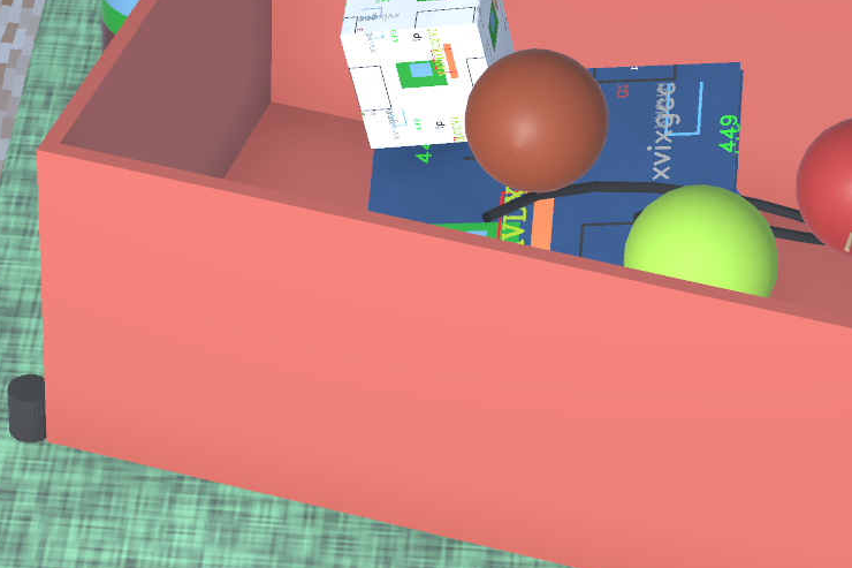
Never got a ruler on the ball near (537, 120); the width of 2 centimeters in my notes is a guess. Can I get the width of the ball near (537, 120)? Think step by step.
Distance ≈ 183.6 cm
Edge pixels: (485, 171), (586, 70)
Span in pixels = √((586 − 485)² + (171 − 70)²) = 143 px
Focal length ≈ 4000 px
Real span = distance × span in pixels / focal length = 183.6 × 143 / 4000 = 6.6 cm
